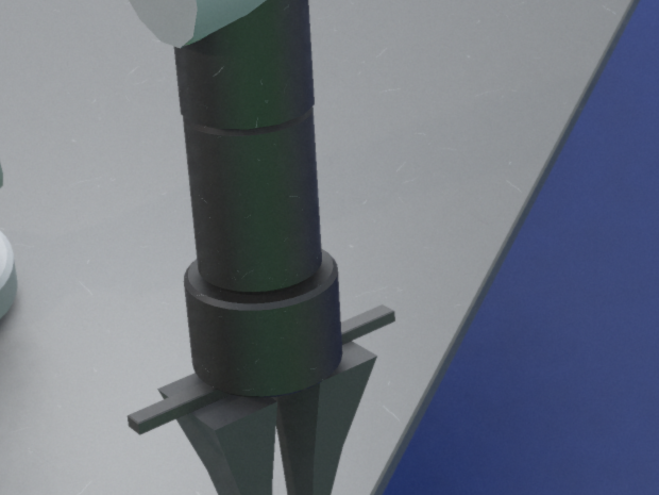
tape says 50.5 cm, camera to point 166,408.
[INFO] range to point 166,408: 50.5 cm
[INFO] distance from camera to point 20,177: 95.2 cm
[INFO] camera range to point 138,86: 101.4 cm
